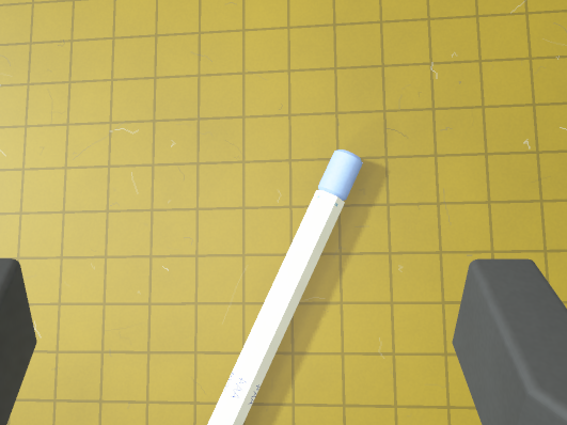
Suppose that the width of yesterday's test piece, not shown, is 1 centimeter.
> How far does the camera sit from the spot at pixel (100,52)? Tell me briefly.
Around 23 centimeters.
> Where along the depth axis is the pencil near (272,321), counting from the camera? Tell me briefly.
That's 20 centimeters.
